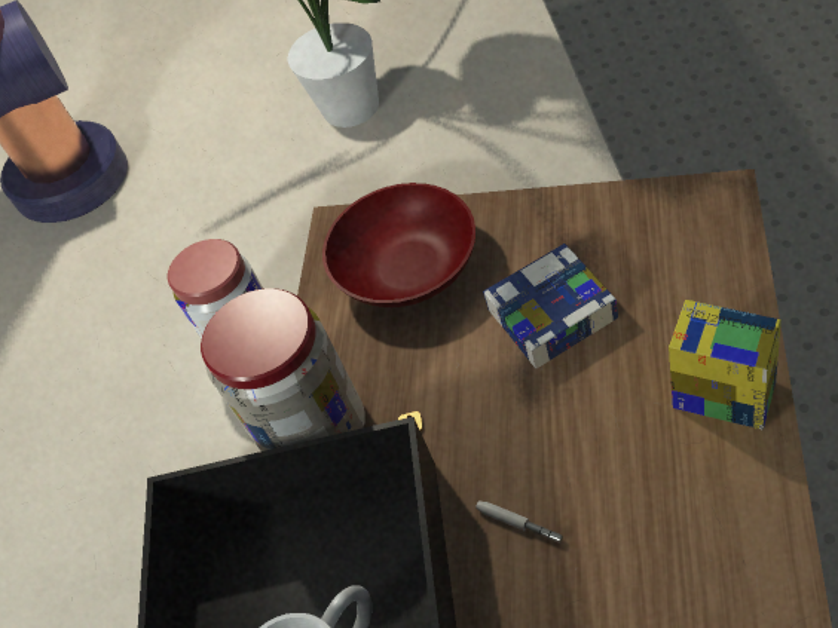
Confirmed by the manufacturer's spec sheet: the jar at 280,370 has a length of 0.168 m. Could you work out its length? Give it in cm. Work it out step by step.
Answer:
True span ≈ 16.8 cm (as stated)
There's nothing to calculate: the length is 16.8 cm.
